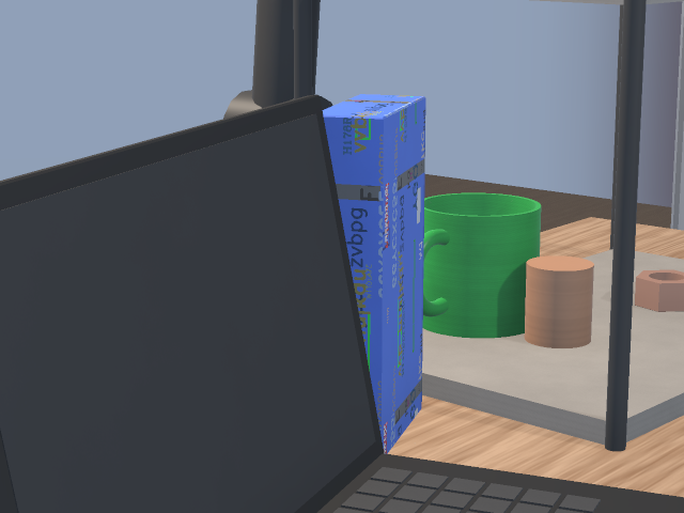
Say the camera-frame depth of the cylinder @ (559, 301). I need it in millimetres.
949 millimeters, roughly.
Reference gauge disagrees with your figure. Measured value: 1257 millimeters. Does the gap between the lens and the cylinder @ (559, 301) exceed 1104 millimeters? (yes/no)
Yes.
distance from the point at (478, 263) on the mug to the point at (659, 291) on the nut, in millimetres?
It comes to 200 millimeters.
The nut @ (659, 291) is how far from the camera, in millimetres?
Depth: 1376 millimeters.
